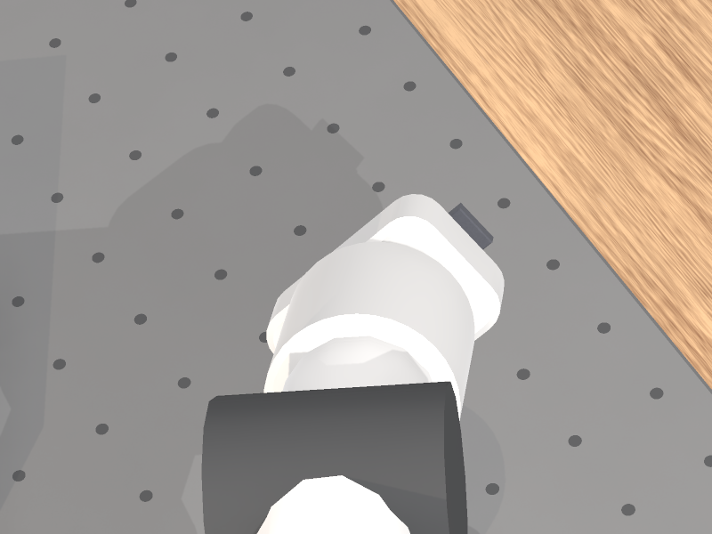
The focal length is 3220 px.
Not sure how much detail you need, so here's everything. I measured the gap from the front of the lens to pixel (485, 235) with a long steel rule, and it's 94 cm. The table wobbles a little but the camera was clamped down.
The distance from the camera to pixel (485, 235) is 94 cm.
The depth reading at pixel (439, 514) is 80.1 cm.
